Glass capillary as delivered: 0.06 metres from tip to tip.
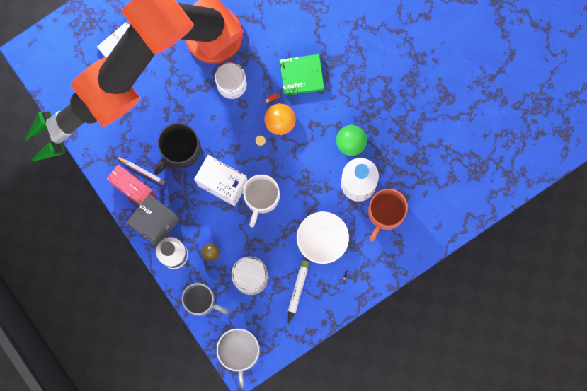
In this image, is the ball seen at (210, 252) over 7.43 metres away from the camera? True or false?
false
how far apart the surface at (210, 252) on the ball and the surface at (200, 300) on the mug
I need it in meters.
0.11 metres
